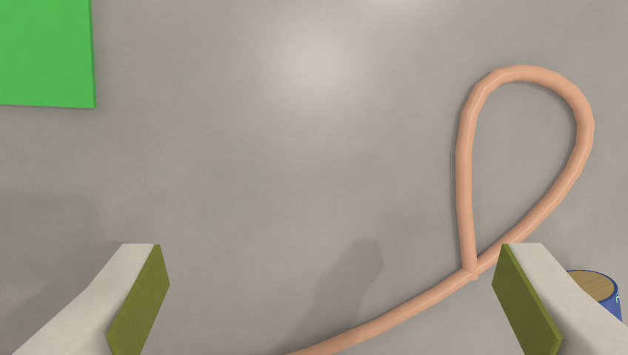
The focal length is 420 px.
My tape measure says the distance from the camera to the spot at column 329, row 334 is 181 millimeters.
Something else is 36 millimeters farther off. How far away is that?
It works out to 217 millimeters.
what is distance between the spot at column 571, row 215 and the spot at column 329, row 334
Straight line: 120 millimeters.
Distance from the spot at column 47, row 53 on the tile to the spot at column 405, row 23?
It comes to 123 millimeters.
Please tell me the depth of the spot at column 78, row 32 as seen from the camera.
It's 137 millimeters away.
